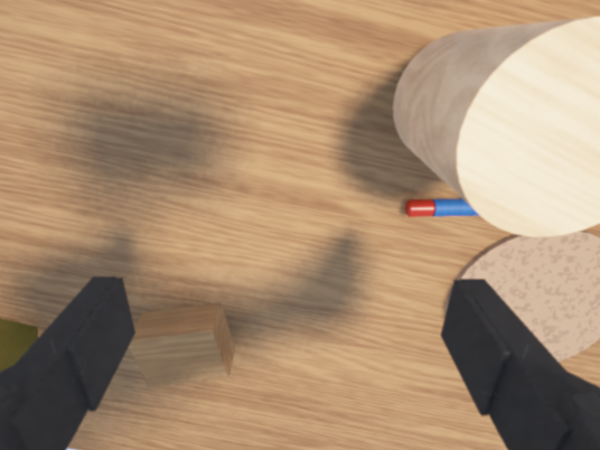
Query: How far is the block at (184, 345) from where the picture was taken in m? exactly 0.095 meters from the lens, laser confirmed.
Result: 0.095 meters
